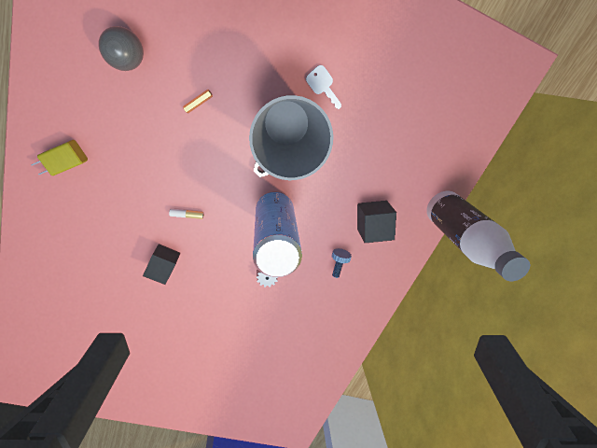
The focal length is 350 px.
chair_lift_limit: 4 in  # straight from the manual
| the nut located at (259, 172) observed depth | 18 in. |
